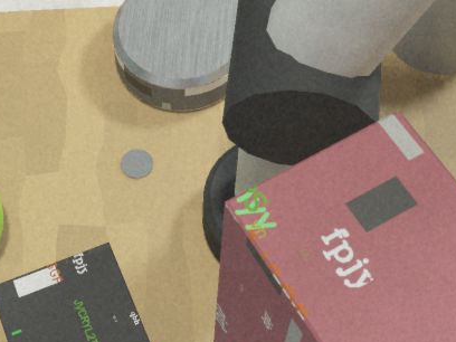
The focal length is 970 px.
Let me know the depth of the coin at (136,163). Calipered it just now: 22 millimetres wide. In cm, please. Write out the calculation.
Physical span = 2.2 cm (your figure)
Edges: (121, 163), (152, 163)
Span in pixels = 152 - 121 = 31 px
Depth = focal length * physical span / span in pixels = 970 * 2.2 / 31 = 68.8 cm
